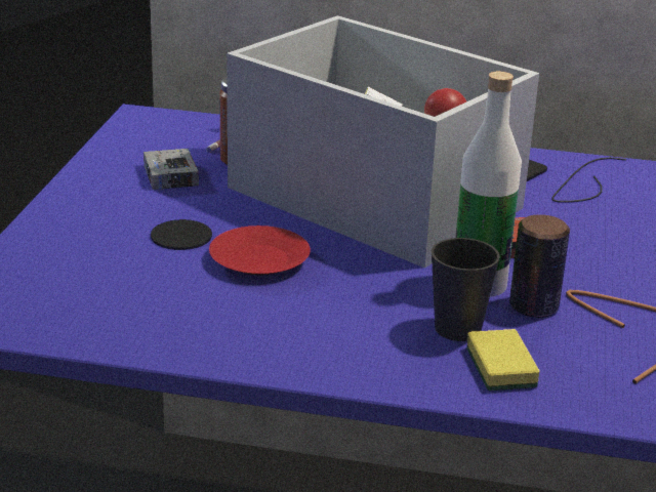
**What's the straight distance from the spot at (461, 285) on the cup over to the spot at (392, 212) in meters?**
0.25m.

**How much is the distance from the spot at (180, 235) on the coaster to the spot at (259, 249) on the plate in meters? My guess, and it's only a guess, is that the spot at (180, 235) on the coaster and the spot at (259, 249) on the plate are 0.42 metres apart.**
0.12m.

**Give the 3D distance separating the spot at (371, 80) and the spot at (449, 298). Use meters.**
0.58m.

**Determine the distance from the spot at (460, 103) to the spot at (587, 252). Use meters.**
0.28m.

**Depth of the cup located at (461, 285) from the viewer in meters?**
1.53m.

